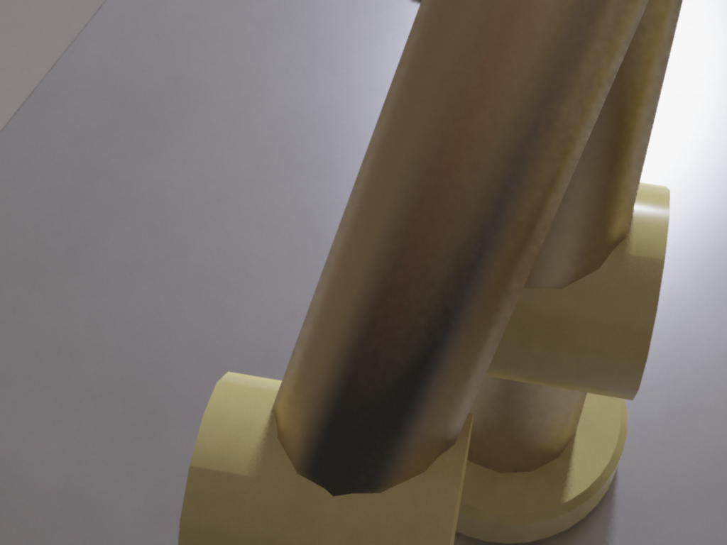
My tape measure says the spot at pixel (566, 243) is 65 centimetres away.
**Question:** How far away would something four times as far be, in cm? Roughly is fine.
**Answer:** 260

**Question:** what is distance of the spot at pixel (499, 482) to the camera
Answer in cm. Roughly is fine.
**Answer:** 84

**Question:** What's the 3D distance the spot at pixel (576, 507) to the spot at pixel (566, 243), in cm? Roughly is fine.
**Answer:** 23

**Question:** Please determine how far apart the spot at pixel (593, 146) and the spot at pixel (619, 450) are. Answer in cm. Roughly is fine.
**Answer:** 29

